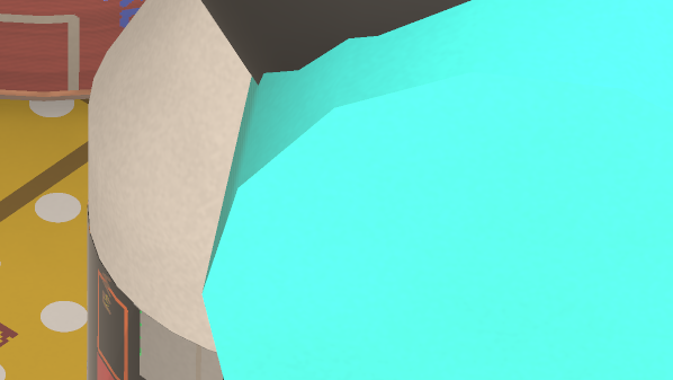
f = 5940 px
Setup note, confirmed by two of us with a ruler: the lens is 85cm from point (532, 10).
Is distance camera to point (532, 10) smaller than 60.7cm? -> nope
